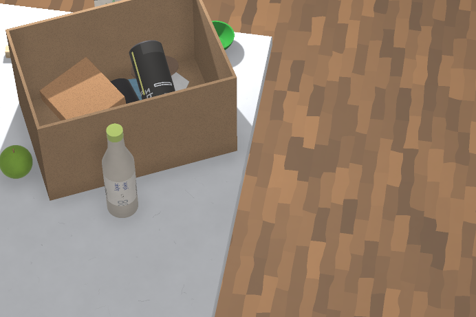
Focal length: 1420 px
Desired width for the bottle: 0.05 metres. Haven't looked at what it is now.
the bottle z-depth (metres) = 2.59
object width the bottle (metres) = 0.06
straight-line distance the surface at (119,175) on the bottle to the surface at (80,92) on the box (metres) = 0.21
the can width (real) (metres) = 0.06
